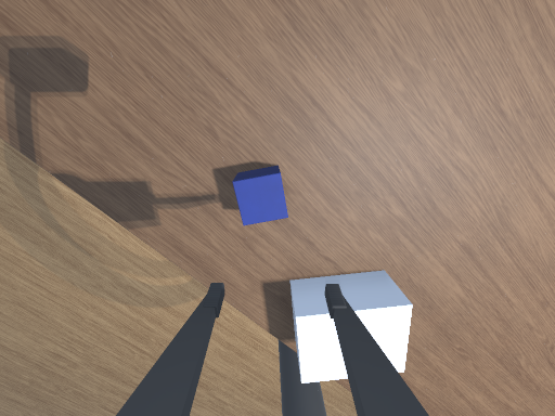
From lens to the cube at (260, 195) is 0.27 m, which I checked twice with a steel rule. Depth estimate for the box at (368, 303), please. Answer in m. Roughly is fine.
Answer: 0.31
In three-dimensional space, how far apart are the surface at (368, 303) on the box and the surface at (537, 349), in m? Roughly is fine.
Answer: 0.43
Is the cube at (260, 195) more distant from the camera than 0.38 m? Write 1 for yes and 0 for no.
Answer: 0
